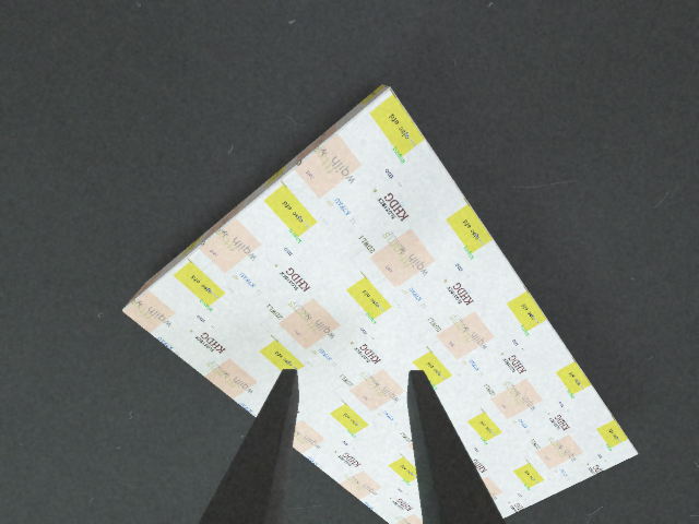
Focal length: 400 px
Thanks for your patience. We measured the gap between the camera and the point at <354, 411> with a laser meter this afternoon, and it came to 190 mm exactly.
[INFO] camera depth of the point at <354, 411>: 190 mm
